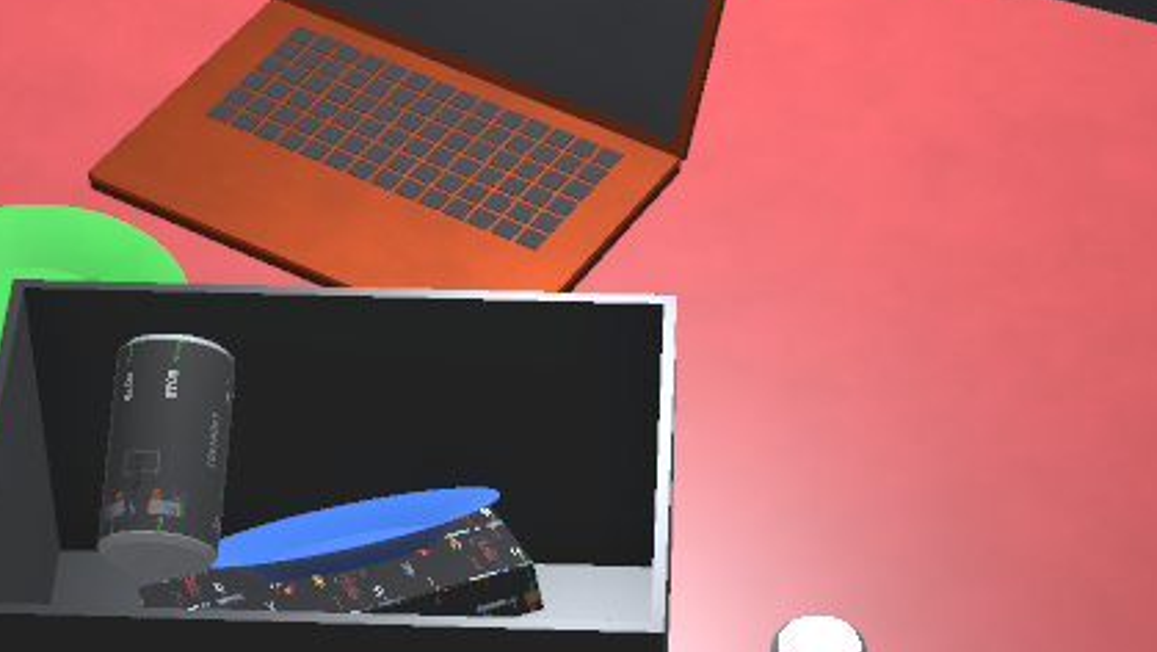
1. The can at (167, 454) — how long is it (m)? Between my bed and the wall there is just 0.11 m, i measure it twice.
0.13 m.
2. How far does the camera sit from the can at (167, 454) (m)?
2.19 m.
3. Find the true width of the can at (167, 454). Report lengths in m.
0.06 m.
